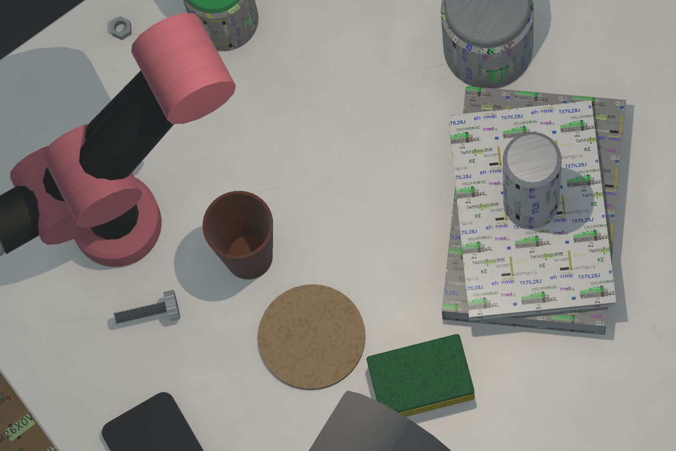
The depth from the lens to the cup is 8.2 ft.
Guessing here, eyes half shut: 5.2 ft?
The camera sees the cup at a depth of 8.2 ft.
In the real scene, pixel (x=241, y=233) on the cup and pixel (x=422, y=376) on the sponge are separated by 0.8 ft, point to point.
